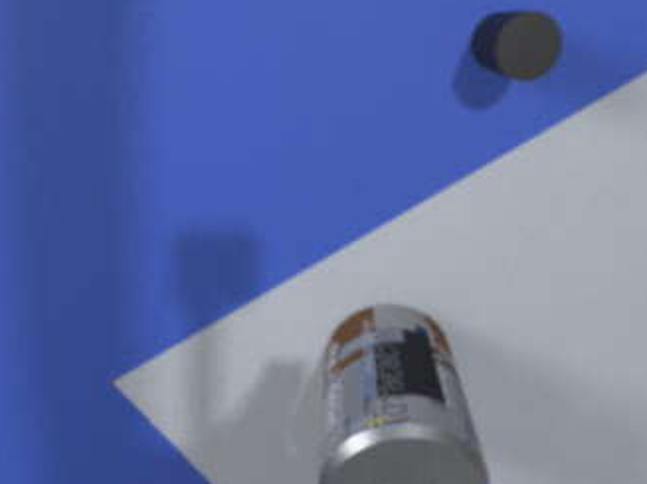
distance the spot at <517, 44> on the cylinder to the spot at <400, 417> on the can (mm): 156
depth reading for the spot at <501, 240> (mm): 302
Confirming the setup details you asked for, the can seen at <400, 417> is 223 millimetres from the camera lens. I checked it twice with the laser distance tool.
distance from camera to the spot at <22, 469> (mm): 376
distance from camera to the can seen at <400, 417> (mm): 223
